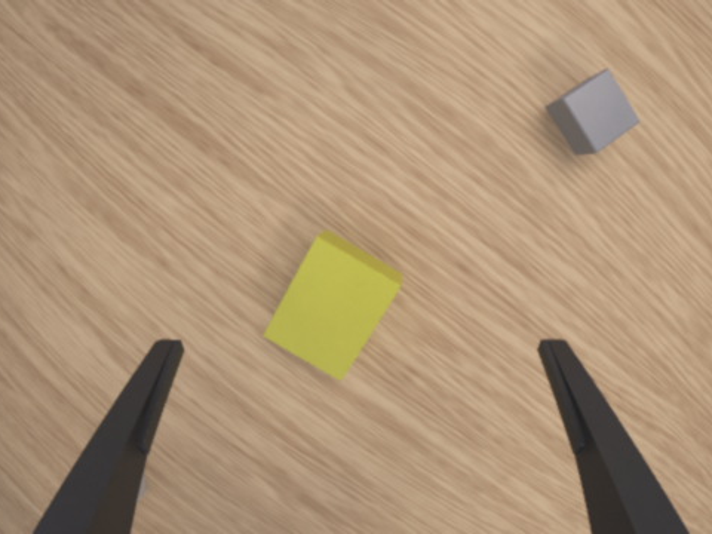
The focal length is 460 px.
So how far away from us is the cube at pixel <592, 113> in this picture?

17.5 cm

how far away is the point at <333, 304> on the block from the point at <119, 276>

13.8 cm

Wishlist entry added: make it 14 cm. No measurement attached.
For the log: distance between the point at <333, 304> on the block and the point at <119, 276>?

13.8 cm

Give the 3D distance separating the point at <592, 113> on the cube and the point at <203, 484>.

31.6 cm

